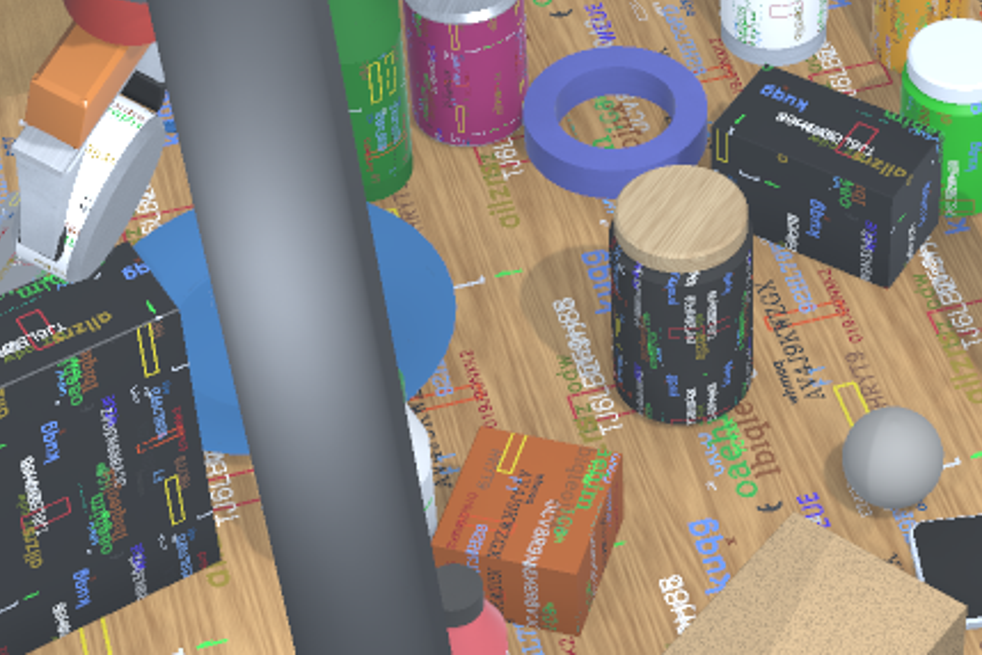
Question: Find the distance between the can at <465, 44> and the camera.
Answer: 1.94 metres

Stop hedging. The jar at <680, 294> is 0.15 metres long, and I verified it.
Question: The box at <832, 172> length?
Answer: 0.15 metres

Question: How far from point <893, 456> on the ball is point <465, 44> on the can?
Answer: 0.39 metres

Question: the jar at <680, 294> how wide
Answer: 0.08 metres

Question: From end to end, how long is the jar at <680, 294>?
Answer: 0.15 metres

